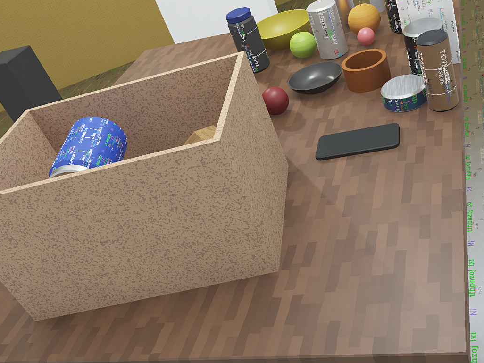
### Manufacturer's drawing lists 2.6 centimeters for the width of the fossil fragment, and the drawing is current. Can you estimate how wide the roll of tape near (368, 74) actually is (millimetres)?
88

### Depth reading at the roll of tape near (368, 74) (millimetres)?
1116

